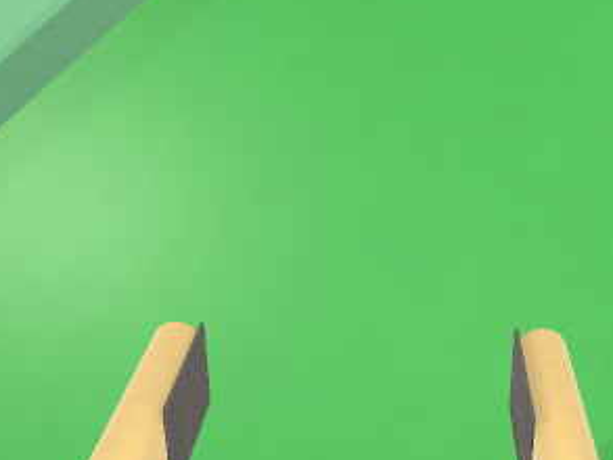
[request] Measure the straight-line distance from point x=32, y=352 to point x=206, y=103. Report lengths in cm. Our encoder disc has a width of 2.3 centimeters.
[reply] 37.9 centimeters
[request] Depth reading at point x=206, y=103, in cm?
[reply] 108.7 centimeters
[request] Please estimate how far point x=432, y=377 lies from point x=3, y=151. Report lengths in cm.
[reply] 62.5 centimeters
